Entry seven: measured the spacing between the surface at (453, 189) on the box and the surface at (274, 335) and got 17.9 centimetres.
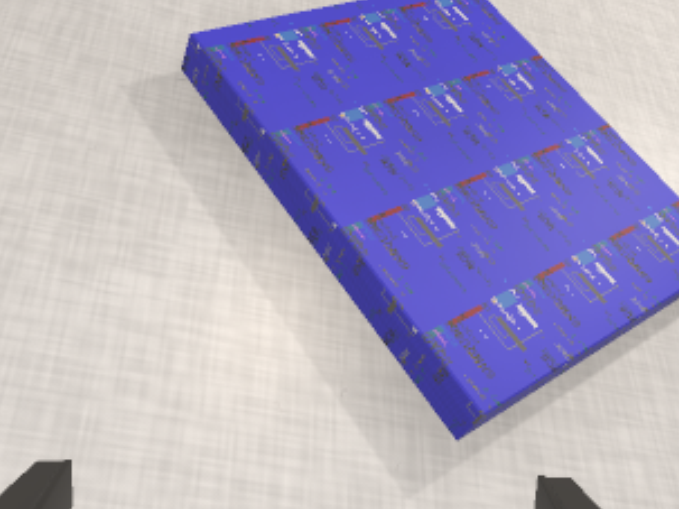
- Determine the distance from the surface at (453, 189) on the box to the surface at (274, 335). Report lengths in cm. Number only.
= 17.9
